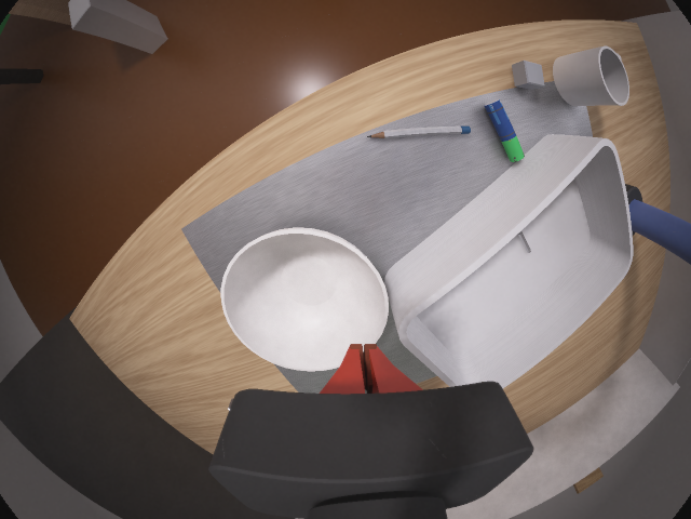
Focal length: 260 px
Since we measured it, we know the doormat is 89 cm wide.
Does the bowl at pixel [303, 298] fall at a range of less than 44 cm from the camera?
Yes.
